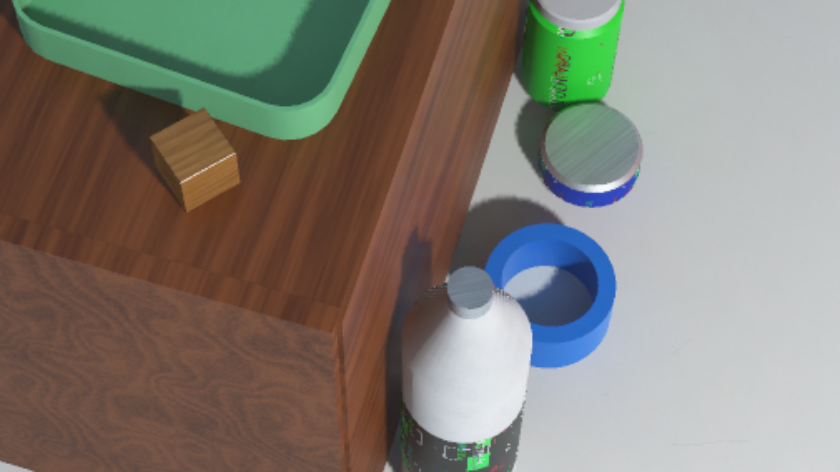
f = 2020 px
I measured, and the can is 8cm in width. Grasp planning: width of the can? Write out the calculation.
Real size = 8.0 cm (your figure)
So the width is 8.0 cm.
